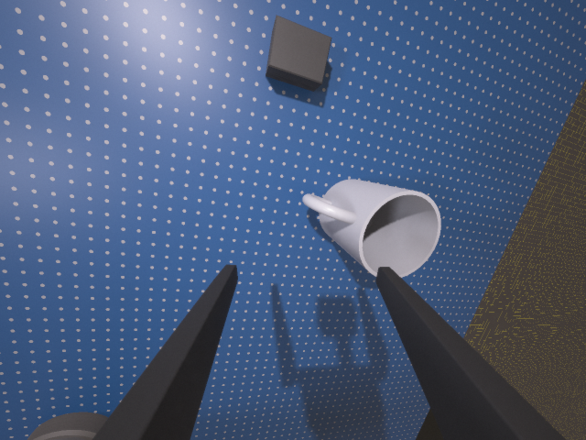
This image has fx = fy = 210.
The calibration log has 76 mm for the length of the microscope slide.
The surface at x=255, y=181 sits 217 mm from the camera.
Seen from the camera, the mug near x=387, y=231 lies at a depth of 232 mm.
